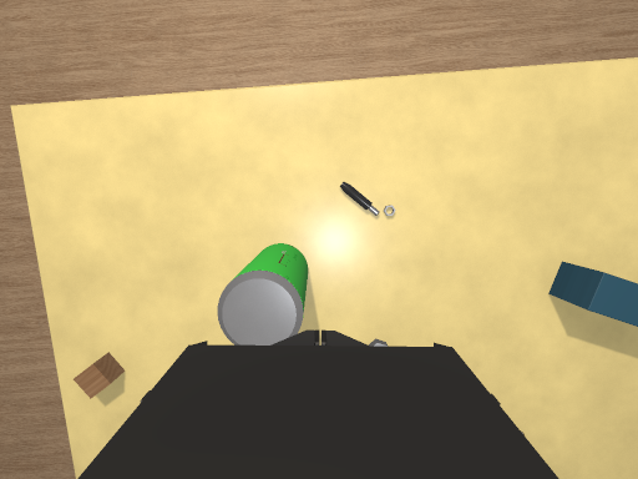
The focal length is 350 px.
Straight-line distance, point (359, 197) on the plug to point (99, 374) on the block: 0.297 meters.
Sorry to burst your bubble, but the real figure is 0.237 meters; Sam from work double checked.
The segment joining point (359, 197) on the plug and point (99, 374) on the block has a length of 0.237 meters.
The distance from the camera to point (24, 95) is 0.84 meters.
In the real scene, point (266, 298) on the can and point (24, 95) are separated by 1.03 meters, point to point.
